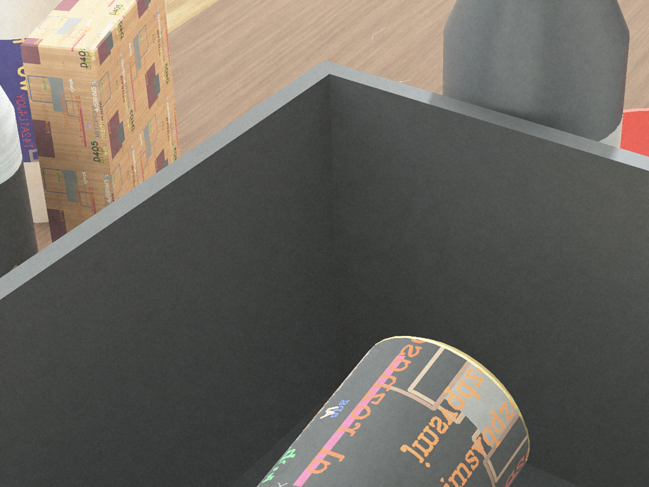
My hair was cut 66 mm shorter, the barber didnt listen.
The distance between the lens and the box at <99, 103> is 705 mm.
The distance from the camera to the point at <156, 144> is 783 mm.
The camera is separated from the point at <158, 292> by 575 mm.
